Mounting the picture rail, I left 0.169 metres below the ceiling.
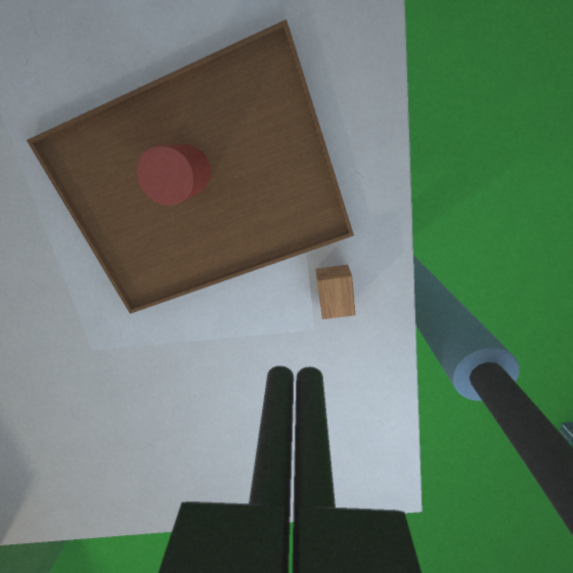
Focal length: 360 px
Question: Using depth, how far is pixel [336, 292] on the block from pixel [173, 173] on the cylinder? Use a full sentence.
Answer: Measured point to point, pixel [336, 292] on the block and pixel [173, 173] on the cylinder are 0.225 metres apart.

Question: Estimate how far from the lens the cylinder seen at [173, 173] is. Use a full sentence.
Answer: The depth of the cylinder seen at [173, 173] is 0.353 metres.

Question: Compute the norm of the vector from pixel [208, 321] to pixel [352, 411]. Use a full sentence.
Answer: The Euclidean distance from pixel [208, 321] to pixel [352, 411] measures 0.264 metres.

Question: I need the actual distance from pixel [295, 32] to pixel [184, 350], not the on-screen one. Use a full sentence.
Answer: Going straight from pixel [295, 32] to pixel [184, 350] covers 0.421 metres.

